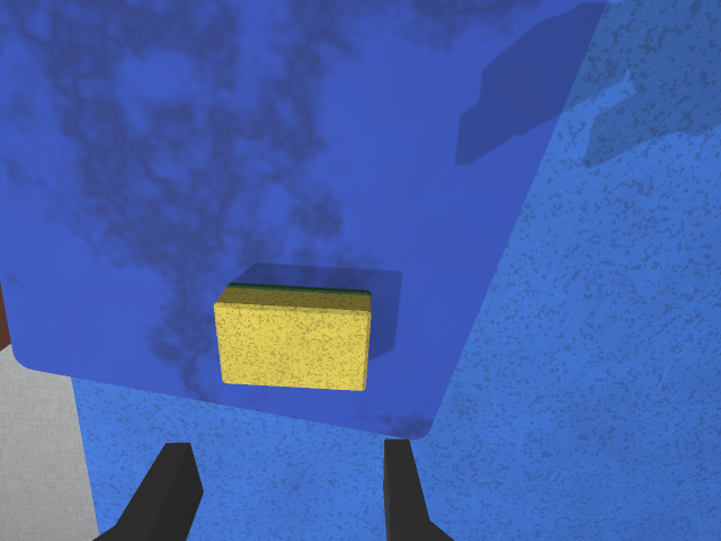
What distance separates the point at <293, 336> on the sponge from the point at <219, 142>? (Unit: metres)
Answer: 0.113
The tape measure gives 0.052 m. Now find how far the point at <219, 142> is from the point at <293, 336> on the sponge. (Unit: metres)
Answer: 0.052
